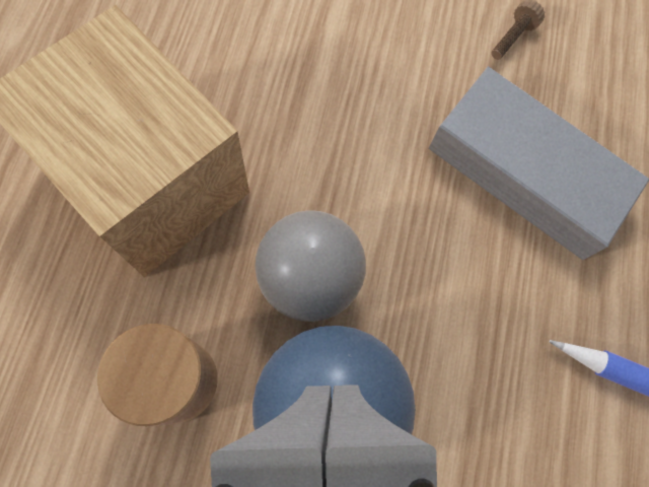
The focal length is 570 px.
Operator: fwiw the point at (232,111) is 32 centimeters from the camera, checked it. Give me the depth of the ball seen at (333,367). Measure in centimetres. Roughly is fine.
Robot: 22 centimeters.
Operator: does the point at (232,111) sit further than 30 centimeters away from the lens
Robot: yes
